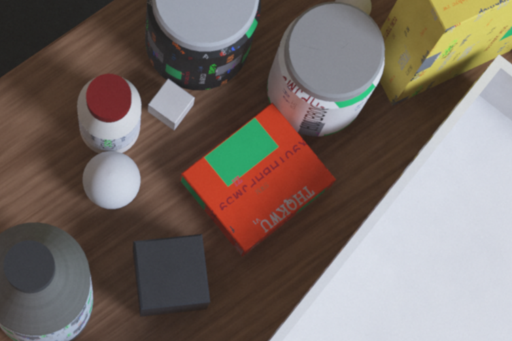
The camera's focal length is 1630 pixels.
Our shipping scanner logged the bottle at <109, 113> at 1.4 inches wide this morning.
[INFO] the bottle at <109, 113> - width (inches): 1.4
